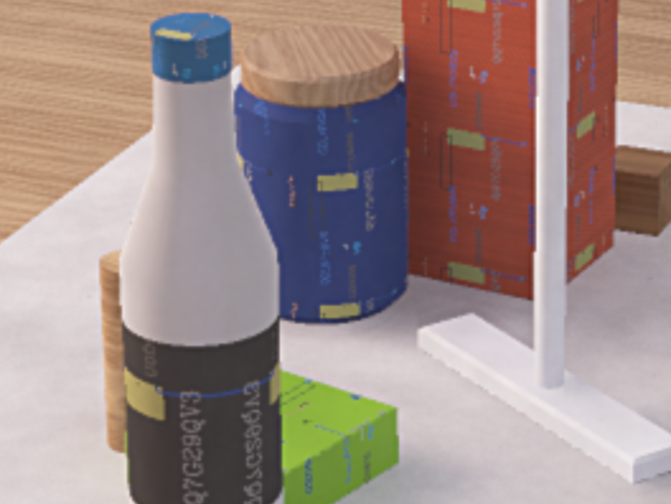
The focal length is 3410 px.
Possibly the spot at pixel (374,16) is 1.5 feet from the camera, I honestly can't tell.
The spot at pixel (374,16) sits 12.6 feet from the camera.
